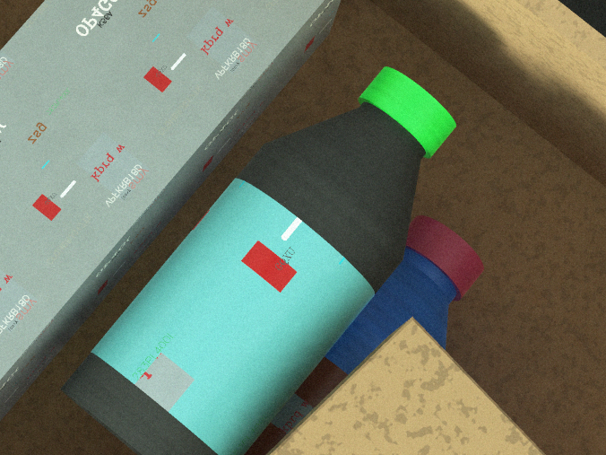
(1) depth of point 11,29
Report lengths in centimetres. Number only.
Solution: 98.4
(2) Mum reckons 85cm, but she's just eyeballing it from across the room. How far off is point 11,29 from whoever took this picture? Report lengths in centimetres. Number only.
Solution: 98.4
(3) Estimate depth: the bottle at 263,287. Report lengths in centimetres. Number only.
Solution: 82.2
